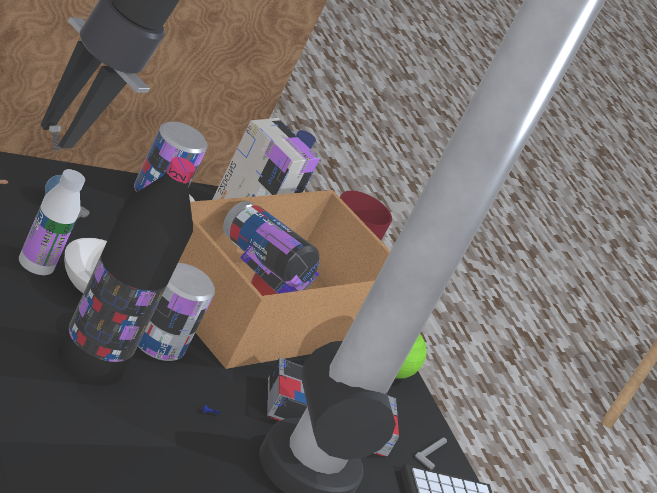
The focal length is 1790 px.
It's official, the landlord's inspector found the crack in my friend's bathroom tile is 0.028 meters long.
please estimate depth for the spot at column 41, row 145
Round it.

2.9 meters

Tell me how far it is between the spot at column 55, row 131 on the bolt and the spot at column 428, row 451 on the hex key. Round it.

0.8 meters

